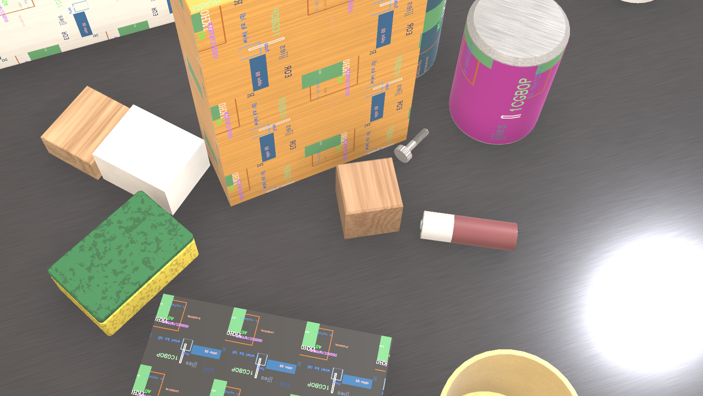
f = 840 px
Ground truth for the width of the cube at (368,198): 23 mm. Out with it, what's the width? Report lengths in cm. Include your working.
Actual size ≈ 2.3 cm (as stated)
No estimate is needed, so the answer is 2.3 cm.
